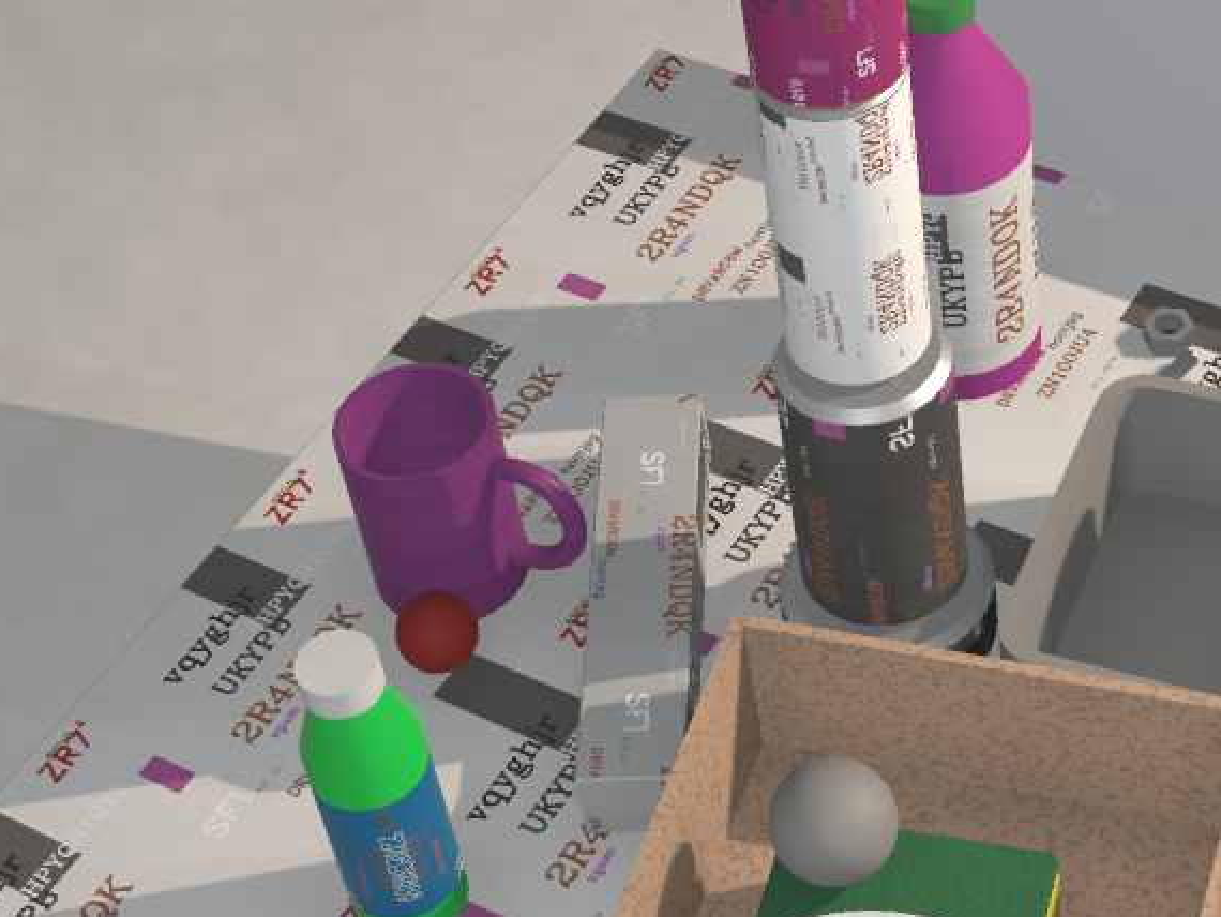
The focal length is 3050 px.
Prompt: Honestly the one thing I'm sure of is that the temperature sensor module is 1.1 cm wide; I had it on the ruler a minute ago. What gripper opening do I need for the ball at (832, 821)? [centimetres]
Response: 4.4 cm

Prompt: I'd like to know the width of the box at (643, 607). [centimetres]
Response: 4.5 cm

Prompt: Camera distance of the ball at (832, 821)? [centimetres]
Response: 106.1 cm

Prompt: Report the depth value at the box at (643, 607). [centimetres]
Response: 120.2 cm

